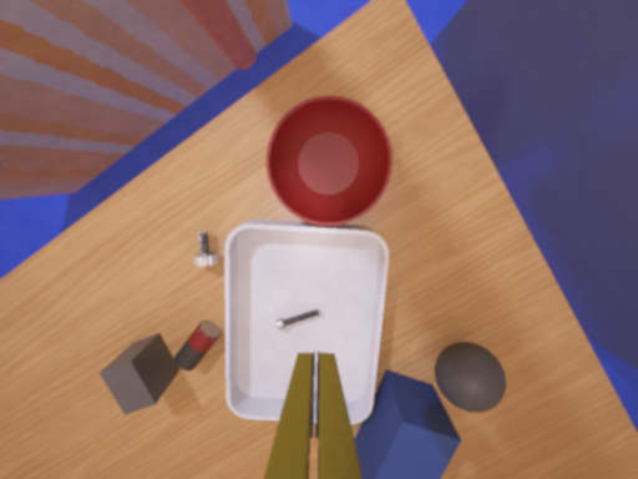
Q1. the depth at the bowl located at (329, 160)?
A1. about 30.6 cm

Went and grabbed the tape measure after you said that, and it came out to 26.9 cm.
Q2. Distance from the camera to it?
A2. 26.9 cm

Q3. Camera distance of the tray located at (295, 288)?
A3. about 29.6 cm

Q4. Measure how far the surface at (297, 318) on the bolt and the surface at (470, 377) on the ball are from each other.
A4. about 15.5 cm

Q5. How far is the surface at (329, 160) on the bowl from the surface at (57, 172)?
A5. about 78.5 cm

